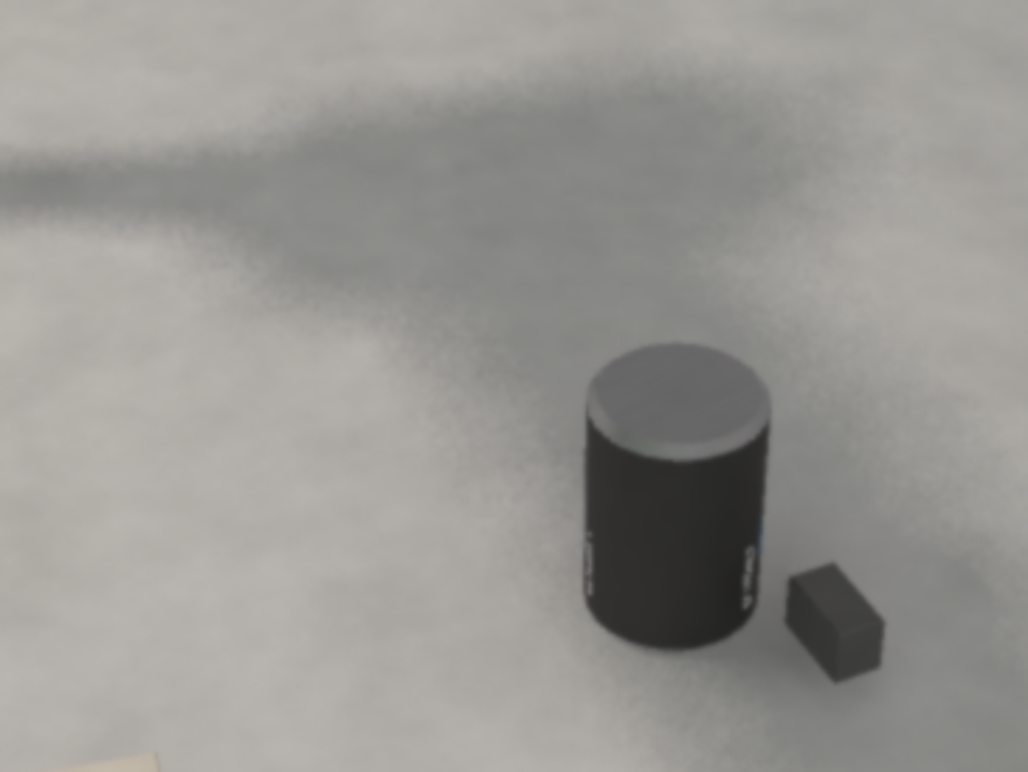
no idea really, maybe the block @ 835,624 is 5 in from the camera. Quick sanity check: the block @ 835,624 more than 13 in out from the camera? yes
